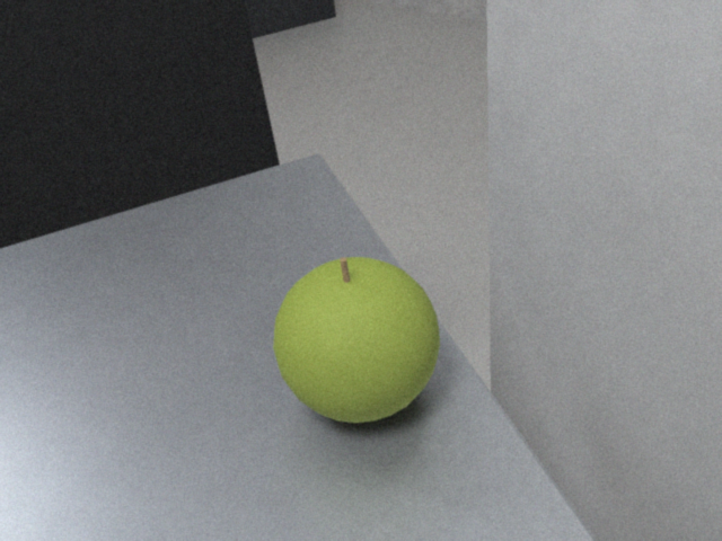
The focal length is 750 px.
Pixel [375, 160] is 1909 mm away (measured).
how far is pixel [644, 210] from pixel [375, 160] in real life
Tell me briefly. 1575 mm
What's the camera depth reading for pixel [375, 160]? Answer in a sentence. That's 1909 mm.
